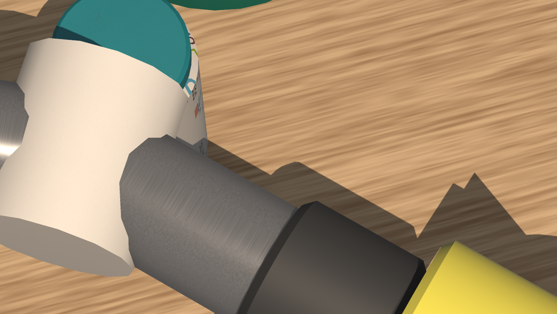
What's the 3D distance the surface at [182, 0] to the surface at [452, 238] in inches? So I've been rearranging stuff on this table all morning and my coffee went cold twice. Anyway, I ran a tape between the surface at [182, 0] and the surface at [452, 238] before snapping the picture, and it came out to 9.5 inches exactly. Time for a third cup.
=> 9.5
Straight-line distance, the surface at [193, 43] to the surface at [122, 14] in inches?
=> 1.8
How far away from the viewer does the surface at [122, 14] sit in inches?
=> 38.5
